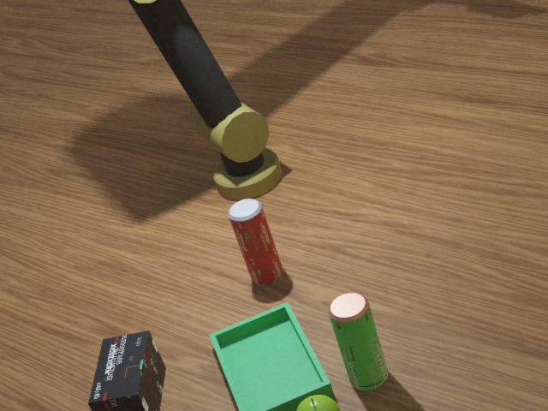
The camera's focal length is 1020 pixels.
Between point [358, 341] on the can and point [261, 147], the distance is 55 centimetres.
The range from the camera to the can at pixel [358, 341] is 129 centimetres.
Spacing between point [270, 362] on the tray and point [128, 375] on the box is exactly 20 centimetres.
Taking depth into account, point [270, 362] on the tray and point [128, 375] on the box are 20 centimetres apart.
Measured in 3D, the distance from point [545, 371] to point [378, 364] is 21 centimetres.
